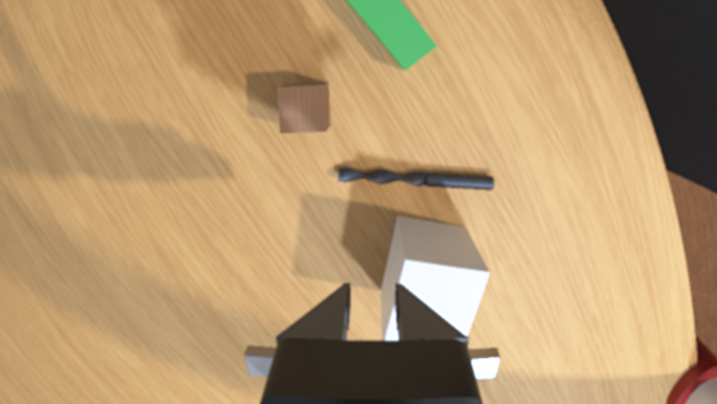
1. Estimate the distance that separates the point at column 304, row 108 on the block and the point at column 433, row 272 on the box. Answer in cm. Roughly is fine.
Somewhere around 12 cm.
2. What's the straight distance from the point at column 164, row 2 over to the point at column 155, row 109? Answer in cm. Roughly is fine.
About 8 cm, straight-line.
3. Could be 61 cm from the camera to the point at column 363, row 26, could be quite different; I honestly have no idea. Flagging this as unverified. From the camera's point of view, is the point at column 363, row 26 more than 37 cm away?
No
